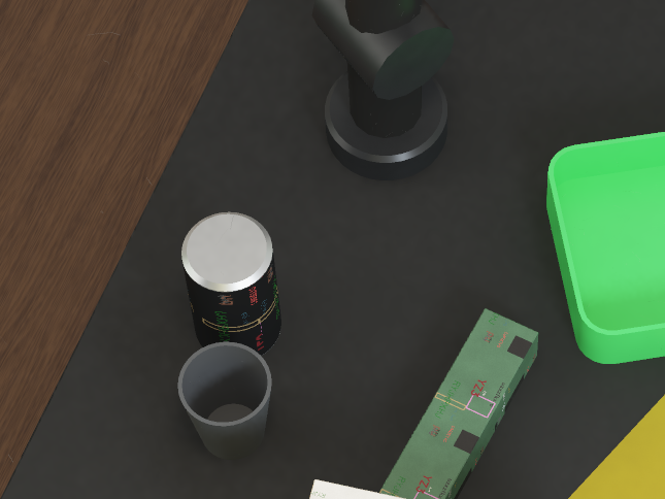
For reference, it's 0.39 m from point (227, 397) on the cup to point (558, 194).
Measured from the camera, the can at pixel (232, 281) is 2.34 m away.
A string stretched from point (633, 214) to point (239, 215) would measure 0.41 m.
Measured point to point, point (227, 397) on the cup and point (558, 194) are 0.39 m apart.
